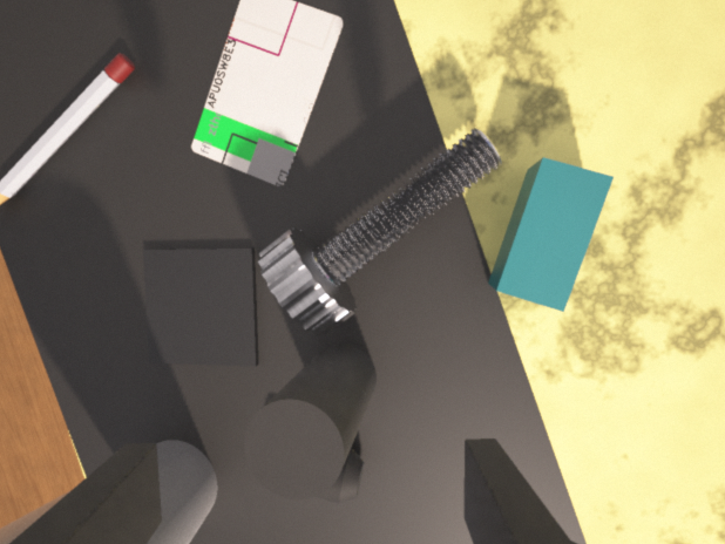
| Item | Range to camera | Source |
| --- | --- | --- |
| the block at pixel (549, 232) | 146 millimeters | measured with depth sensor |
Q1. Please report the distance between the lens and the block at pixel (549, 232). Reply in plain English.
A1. The depth is 146 millimeters.

